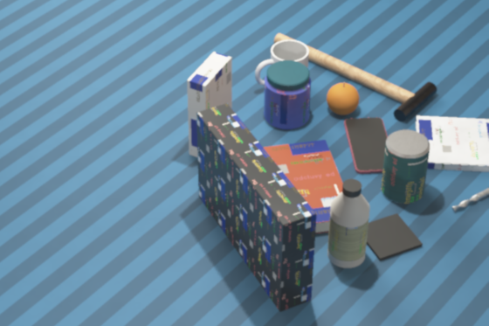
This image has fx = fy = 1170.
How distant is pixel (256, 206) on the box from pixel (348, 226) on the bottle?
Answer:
Somewhere around 0.5 feet.
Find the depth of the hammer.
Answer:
It's 7.4 feet away.
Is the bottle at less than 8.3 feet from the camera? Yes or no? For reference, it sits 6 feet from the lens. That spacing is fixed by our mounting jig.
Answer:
yes
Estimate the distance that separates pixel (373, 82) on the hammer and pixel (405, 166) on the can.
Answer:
I get 1.1 feet.
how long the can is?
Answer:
0.4 feet end to end.
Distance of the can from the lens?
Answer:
It's 6.4 feet away.
